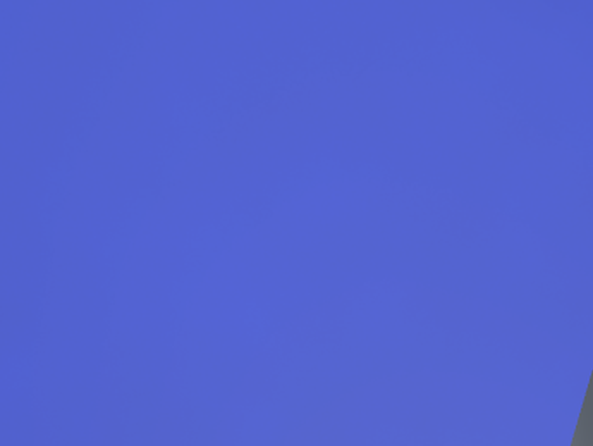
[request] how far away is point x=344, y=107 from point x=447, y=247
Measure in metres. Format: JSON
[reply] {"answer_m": 0.04}
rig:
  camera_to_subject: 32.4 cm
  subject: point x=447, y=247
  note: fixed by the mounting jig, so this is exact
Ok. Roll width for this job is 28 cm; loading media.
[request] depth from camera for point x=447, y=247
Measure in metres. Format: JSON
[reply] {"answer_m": 0.324}
